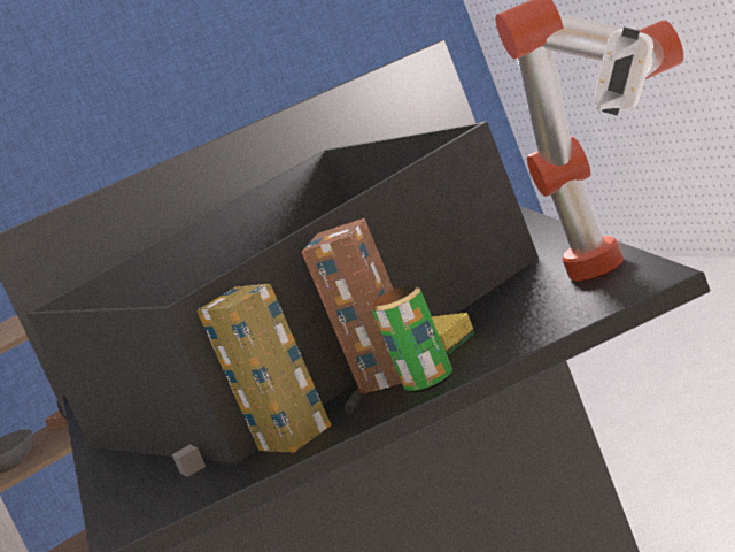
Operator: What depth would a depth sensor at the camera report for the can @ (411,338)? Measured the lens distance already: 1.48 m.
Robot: 1.48 m
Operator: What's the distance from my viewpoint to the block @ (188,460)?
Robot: about 1.53 m
